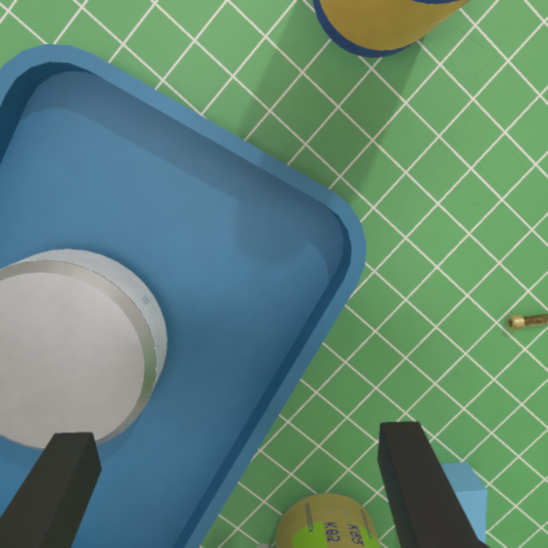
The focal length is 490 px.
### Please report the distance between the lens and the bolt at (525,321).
I'd estimate 0.237 m.

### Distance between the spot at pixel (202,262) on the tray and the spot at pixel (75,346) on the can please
It's about 0.066 m.

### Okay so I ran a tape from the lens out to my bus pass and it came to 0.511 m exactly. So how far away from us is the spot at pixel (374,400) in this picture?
Its depth is about 0.25 m.

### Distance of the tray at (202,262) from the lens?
That's 0.227 m.

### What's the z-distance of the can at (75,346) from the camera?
Somewhere near 0.197 m.

